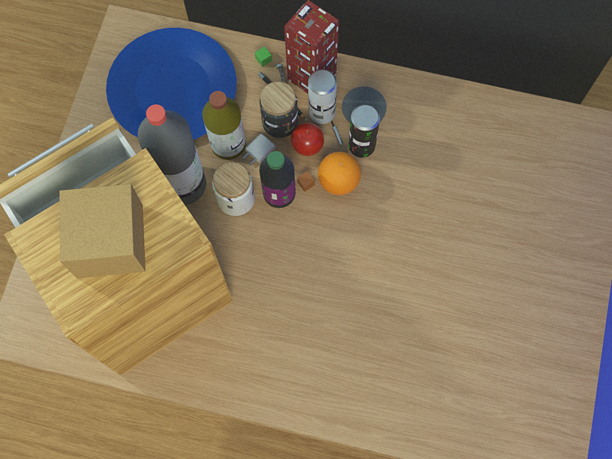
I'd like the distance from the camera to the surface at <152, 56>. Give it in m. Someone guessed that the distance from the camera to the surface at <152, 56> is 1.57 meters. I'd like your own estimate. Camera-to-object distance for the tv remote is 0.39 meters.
1.75 meters.
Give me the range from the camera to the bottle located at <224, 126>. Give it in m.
1.55 meters.
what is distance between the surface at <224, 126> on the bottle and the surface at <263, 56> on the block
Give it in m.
0.25 meters.
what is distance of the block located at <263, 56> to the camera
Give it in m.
1.72 meters.
